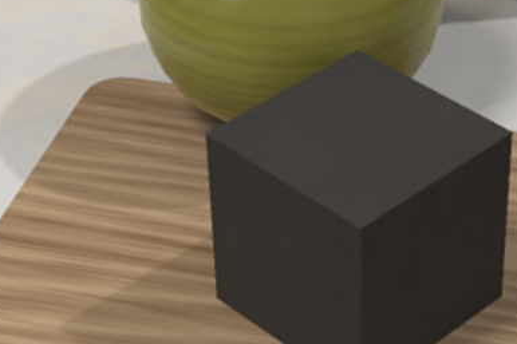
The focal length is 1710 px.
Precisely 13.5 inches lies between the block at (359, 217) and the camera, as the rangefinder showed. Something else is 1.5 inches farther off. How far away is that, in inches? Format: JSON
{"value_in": 15}
